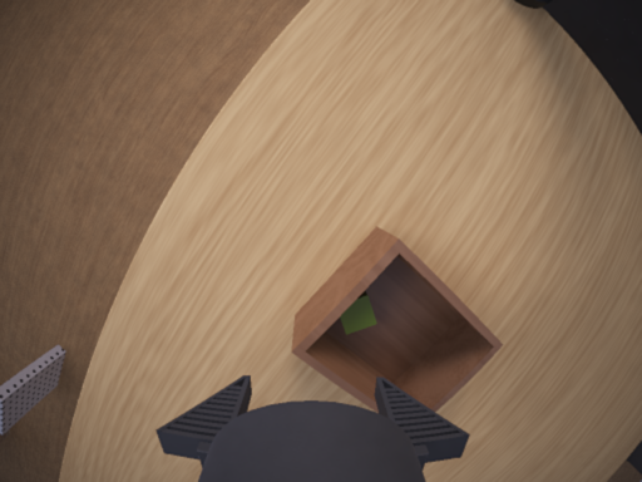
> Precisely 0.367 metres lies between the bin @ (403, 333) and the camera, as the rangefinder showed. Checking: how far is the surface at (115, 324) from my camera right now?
Around 0.357 metres
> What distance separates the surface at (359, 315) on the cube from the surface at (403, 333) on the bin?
Around 0.08 metres
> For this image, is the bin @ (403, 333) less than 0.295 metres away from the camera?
No
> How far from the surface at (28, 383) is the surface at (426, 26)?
Around 2.022 metres
